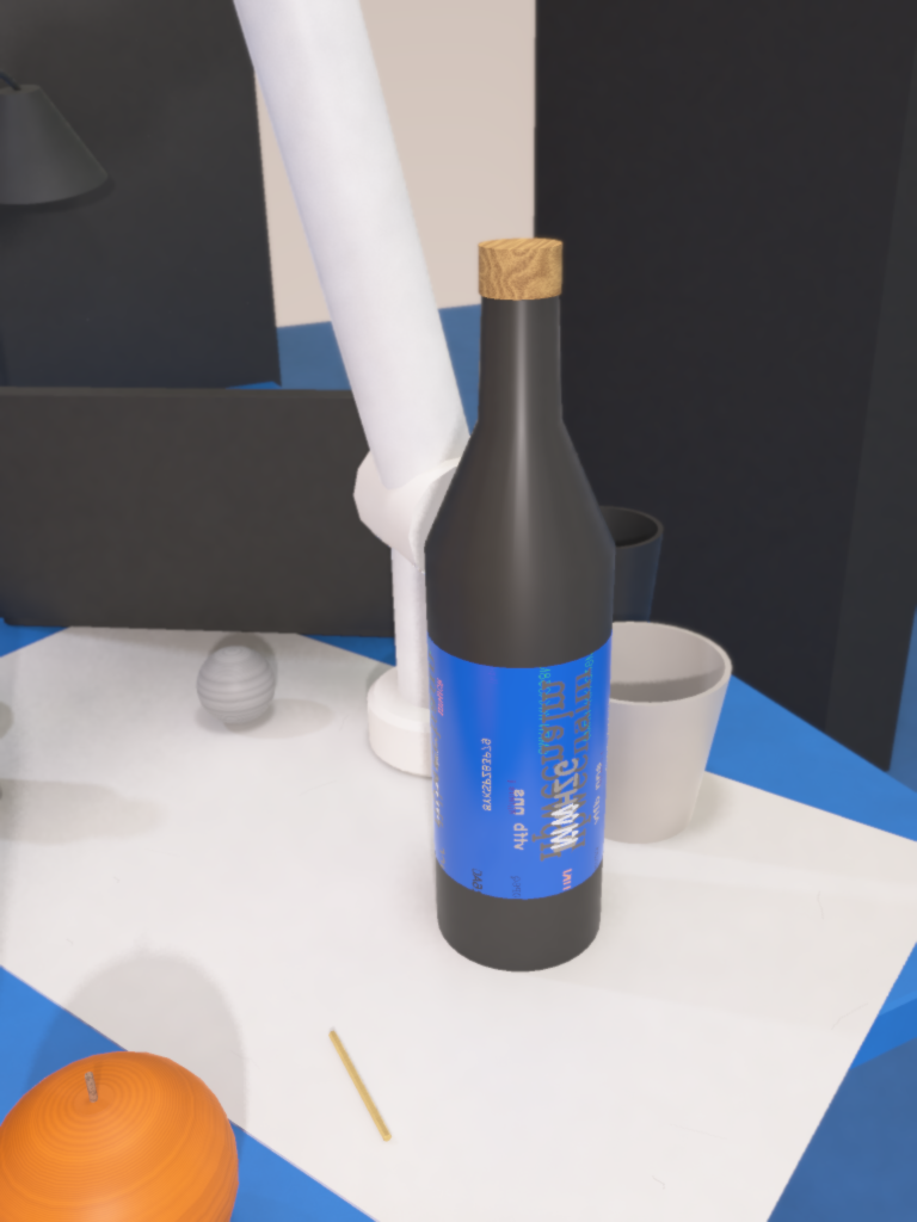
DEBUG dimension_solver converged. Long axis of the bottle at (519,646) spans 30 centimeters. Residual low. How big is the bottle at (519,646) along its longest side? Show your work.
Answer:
Actual size ≈ 30.0 cm, as given
There's nothing to calculate: the length is 30.0 cm.
